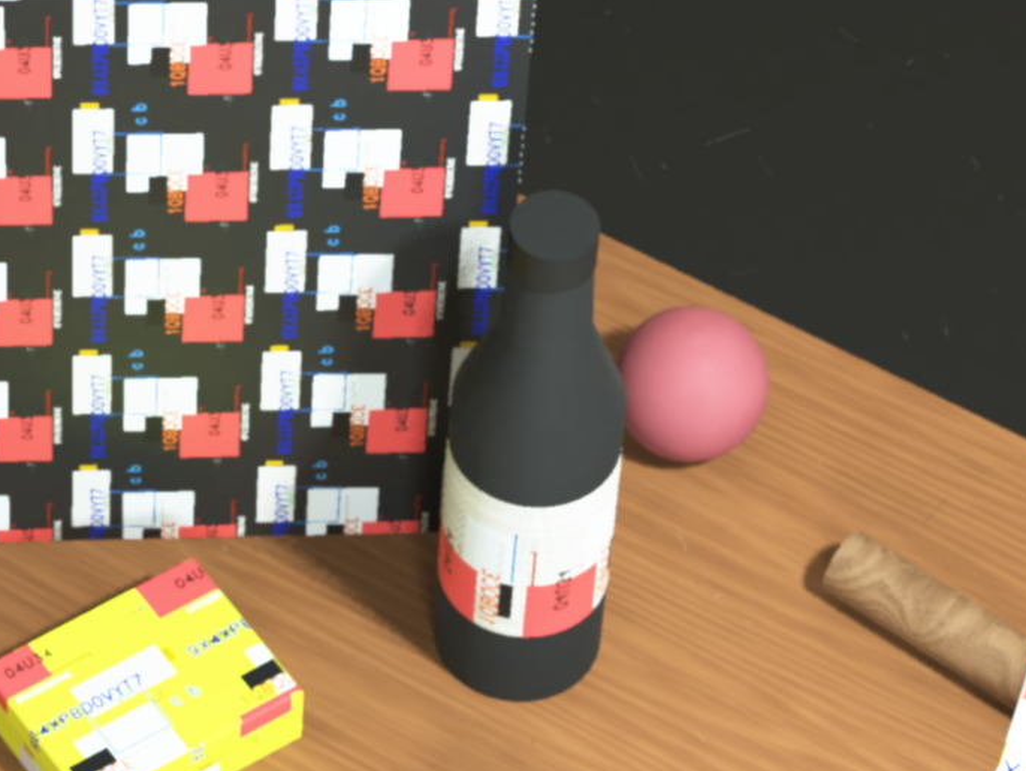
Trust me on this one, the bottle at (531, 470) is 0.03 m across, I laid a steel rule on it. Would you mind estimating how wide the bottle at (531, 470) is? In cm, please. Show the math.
Real size = 3.0 cm (your figure)
Answer: 3.0 cm
